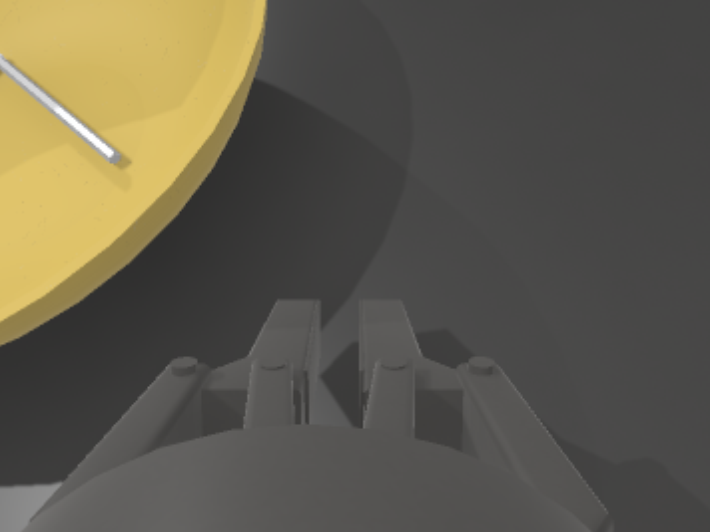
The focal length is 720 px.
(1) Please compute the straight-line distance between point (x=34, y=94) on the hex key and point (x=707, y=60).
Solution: Approximately 21.3 cm
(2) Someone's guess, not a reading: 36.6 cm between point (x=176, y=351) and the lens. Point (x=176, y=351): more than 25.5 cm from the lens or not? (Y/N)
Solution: N
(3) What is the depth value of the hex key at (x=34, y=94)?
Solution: Approximately 24.1 cm
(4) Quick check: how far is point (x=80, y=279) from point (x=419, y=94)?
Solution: Approximately 11.1 cm
